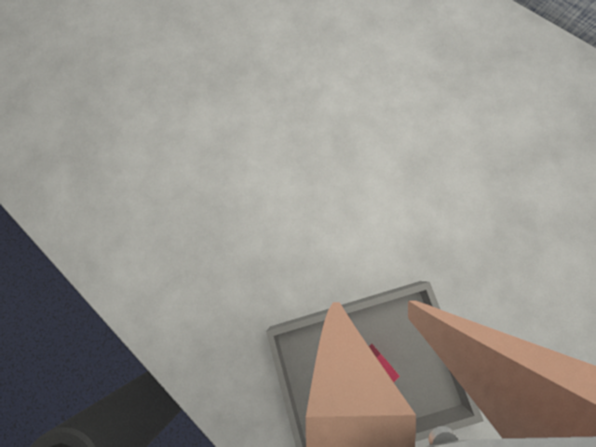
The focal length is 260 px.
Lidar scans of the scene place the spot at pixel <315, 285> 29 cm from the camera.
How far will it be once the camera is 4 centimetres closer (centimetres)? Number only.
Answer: 25
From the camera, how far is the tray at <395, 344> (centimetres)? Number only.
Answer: 27.2
